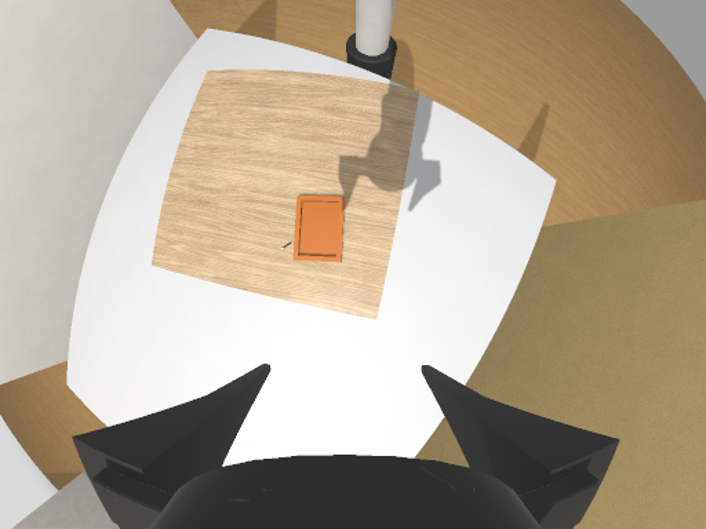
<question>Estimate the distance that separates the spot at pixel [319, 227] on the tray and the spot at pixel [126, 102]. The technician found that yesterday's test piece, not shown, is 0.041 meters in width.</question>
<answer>0.546 meters</answer>
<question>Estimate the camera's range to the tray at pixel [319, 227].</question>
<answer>0.426 meters</answer>
